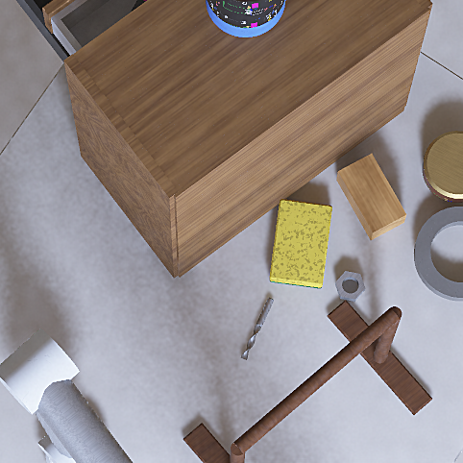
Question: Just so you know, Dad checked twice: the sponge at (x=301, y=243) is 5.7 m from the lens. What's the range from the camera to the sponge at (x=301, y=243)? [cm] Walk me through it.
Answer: Distance: about 570.0 cm (your figure)
There's nothing to calculate: the depth is 570.0 cm.
